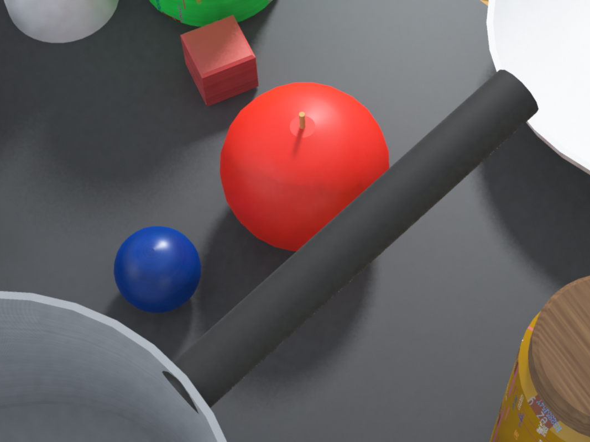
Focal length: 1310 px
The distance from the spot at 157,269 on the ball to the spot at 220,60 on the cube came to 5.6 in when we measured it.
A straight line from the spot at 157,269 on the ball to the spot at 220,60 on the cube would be 5.6 in long.
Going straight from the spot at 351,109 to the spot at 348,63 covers 4.4 in.
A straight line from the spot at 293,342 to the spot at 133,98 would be 7.4 in long.
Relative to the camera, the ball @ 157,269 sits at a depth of 27.2 in.
